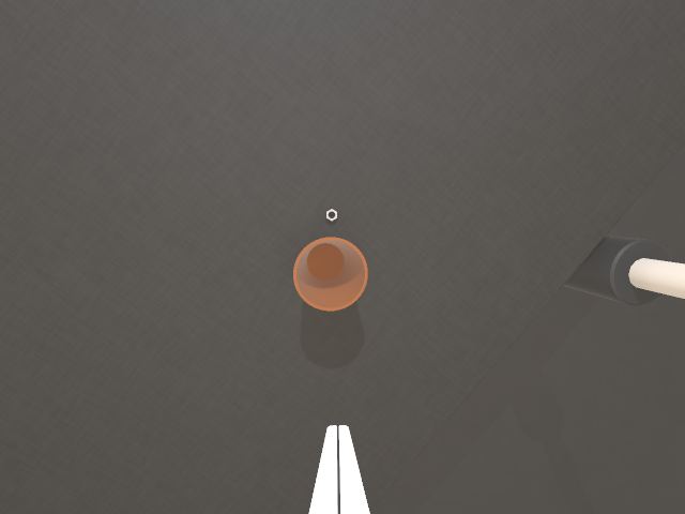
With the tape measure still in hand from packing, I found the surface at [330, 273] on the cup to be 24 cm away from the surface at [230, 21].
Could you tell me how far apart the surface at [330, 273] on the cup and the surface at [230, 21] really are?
24 cm

